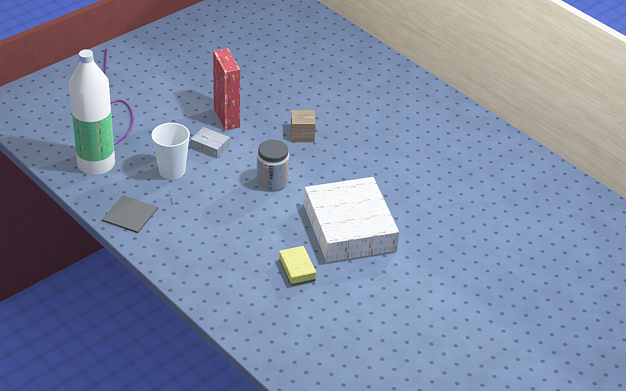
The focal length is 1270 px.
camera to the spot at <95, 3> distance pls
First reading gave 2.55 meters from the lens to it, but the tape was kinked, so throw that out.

Around 3.27 meters.

